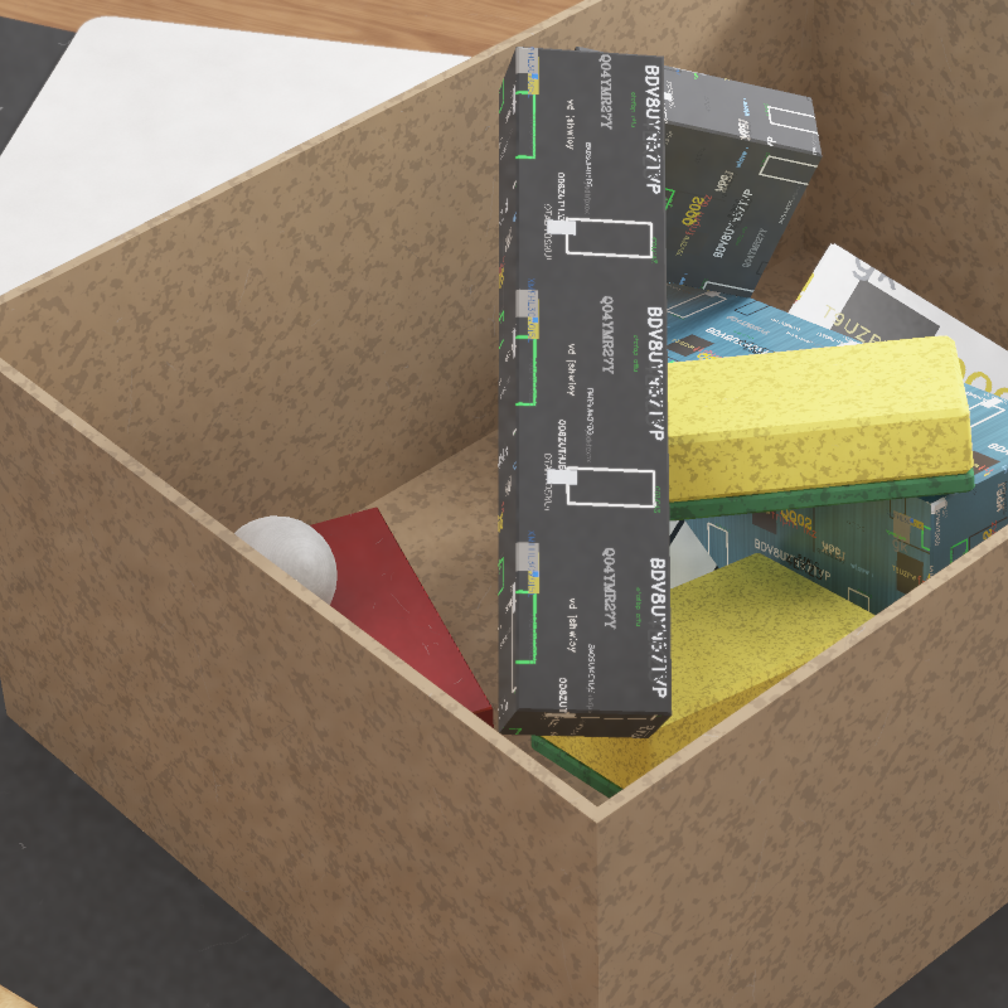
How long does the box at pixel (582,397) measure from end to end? Approximately 208 millimeters.
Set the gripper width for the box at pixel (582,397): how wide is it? Approximately 50 millimeters.
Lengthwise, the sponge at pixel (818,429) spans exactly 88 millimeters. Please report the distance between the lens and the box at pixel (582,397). Approximately 921 millimeters.
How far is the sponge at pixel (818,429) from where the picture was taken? Approximately 956 millimeters.
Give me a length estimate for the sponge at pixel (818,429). 88 millimeters.
